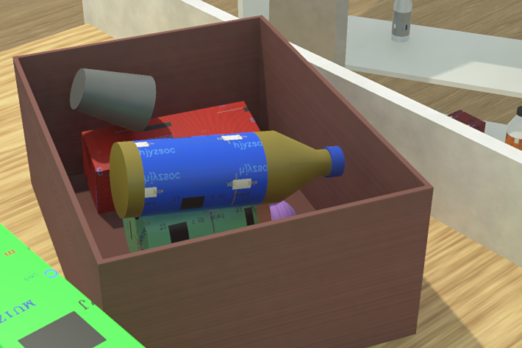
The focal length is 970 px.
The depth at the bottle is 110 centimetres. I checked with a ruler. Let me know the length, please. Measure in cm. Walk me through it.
Depth = 110.0 cm (from the question)
Opposite edges: (110, 181), (344, 161)
Size in the image = √((344 − 110)² + (181 − 161)²) = 235 px
True size = depth × size in the image ÷ focal length = 110.0 × 235 ÷ 970 = 26.6 cm
